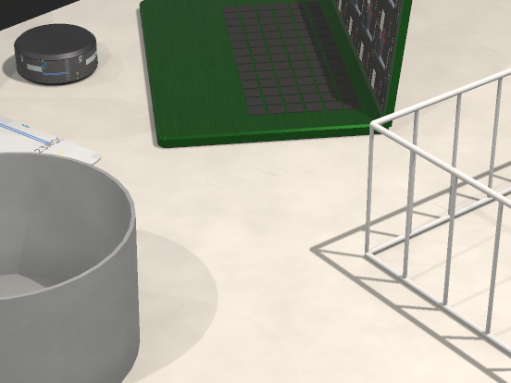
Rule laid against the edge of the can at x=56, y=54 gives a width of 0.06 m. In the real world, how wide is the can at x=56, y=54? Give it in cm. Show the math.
Actual size = 6.0 cm (your figure)
Answer: 6.0 cm
